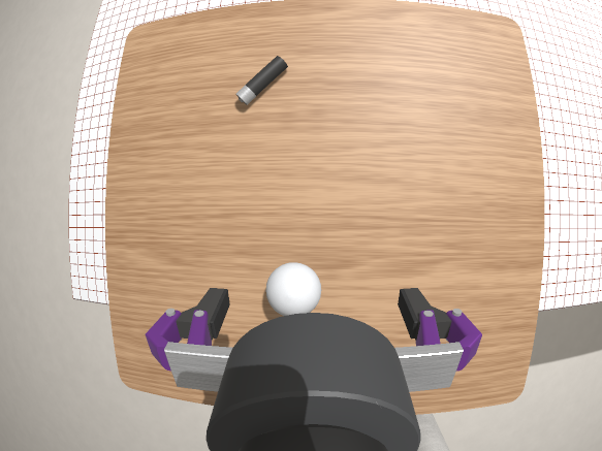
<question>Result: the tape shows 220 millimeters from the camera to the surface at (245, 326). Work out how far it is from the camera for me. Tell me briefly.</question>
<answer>Depth: 220 millimeters.</answer>
